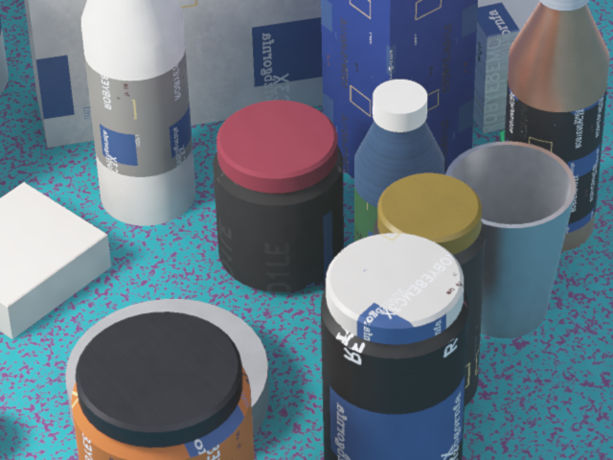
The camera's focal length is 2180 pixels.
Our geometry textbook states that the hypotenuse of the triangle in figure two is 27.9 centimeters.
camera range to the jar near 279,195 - 125.6 centimeters
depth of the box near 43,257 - 129.7 centimeters
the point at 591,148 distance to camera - 128.5 centimeters
